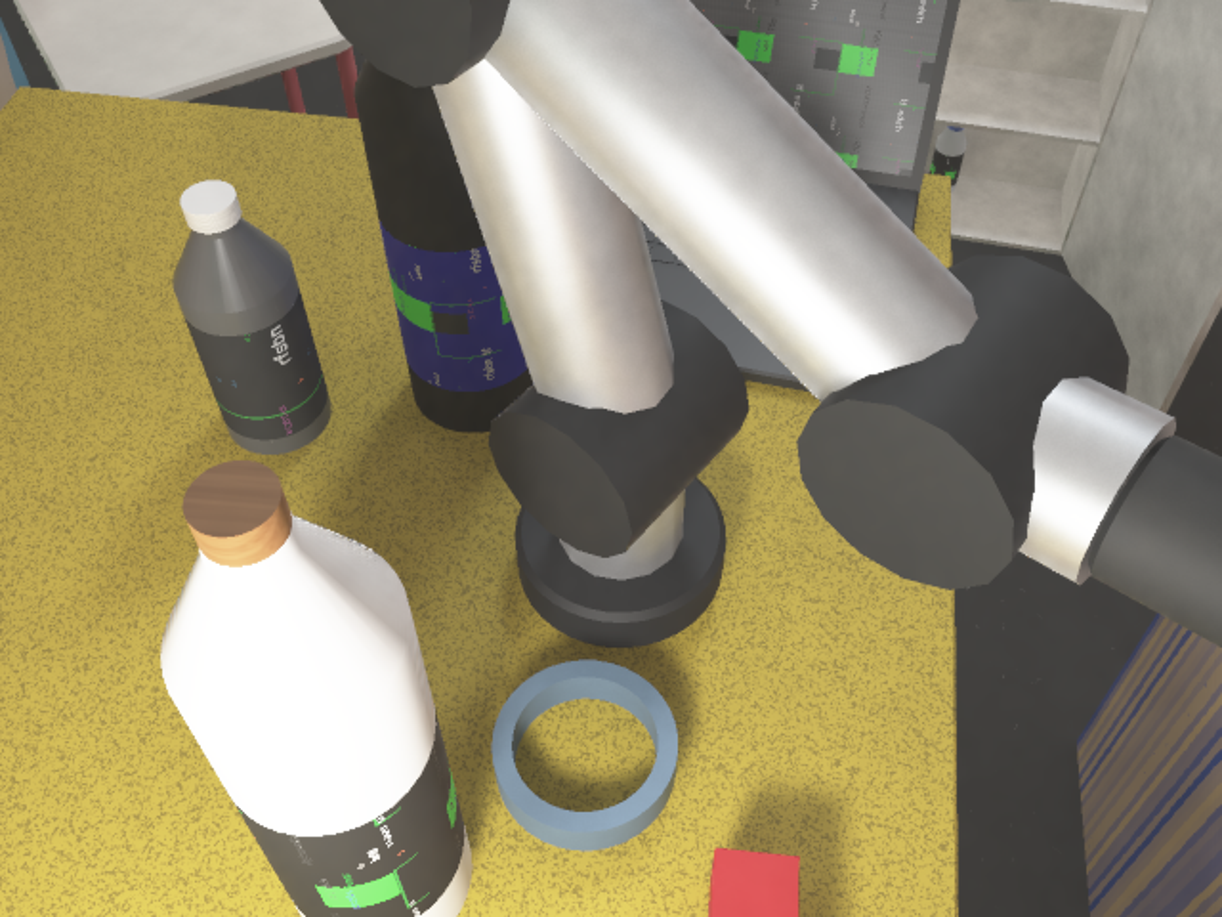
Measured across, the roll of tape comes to 4 inches.
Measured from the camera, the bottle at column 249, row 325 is 28 inches away.
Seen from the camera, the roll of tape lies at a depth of 26 inches.
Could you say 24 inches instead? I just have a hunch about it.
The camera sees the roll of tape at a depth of 26 inches.
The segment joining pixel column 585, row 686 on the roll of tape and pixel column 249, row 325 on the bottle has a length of 11 inches.
